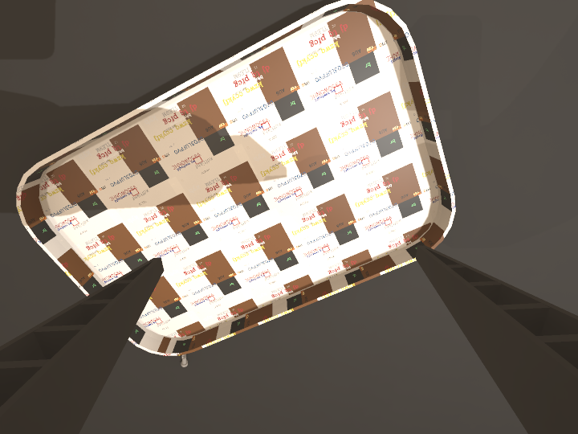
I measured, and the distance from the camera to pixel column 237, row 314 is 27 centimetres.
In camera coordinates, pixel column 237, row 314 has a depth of 27 centimetres.
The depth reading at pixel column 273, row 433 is 34.2 centimetres.
